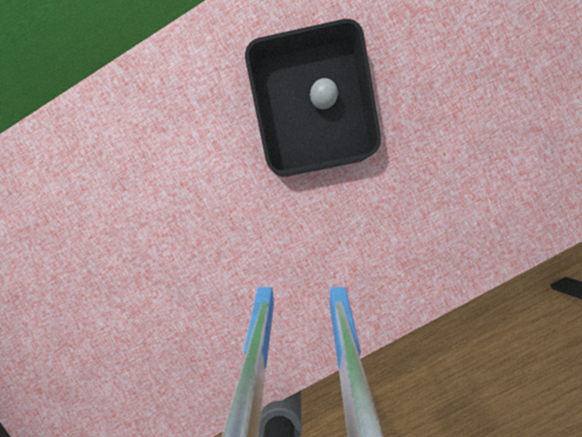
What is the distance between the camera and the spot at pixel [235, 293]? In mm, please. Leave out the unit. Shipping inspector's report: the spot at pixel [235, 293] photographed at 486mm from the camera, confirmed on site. 486
